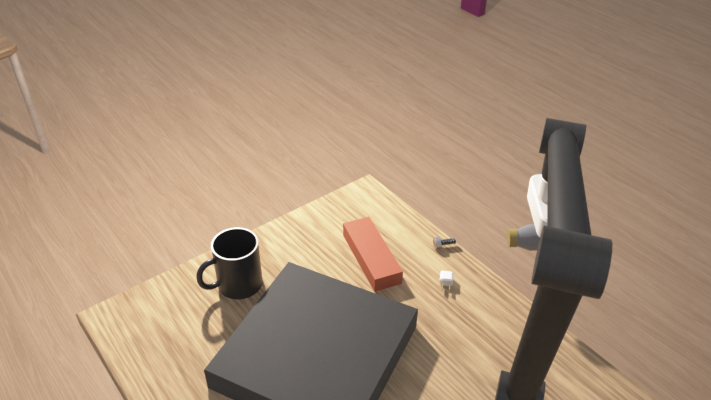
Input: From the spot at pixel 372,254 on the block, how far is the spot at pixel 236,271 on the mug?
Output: Roughly 0.25 m.
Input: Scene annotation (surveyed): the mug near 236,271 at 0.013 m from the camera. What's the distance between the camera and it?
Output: That 0.013 m doesn't fit this picture. I'd estimate 1.12 m.
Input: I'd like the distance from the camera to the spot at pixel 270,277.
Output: Roughly 1.21 m.
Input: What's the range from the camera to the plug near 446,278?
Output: Roughly 1.18 m.
